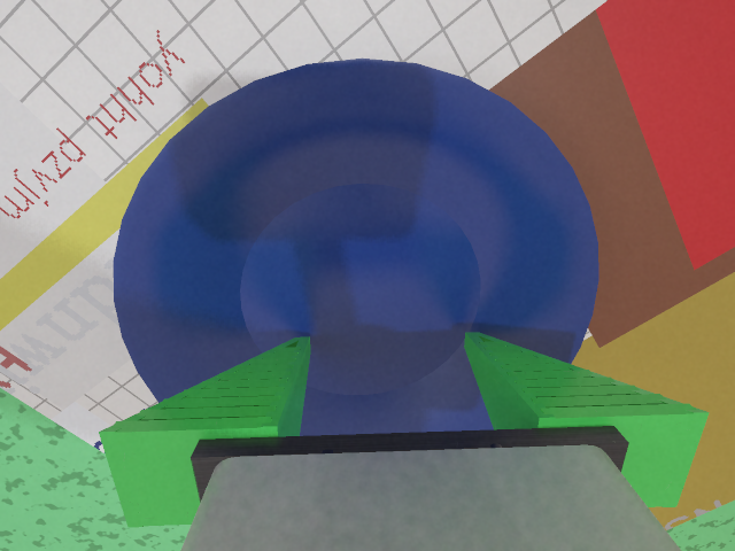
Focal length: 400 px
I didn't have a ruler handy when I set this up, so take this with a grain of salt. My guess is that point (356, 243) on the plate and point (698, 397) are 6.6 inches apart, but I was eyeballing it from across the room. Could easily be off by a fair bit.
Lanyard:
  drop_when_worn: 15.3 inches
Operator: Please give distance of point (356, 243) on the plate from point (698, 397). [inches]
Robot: 6.9 inches
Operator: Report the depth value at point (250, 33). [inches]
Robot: 4.3 inches
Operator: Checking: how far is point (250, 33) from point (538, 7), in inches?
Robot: 3.1 inches
